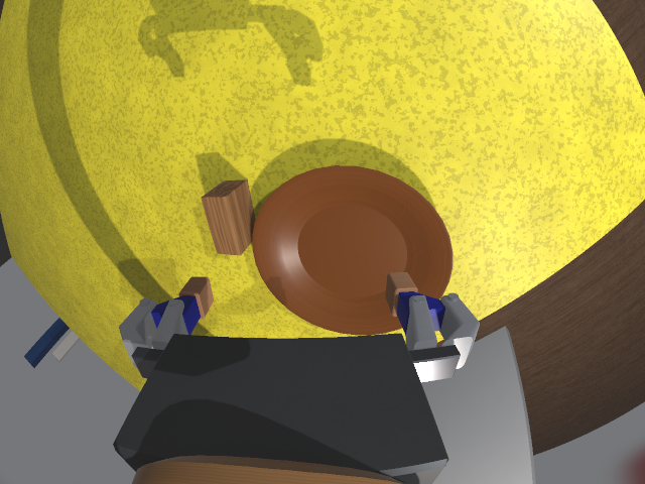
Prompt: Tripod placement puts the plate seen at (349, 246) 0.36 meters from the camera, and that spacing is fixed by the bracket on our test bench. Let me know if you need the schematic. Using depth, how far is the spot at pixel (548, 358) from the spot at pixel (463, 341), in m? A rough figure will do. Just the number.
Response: 2.89

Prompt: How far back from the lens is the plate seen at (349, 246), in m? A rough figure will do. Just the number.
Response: 0.36

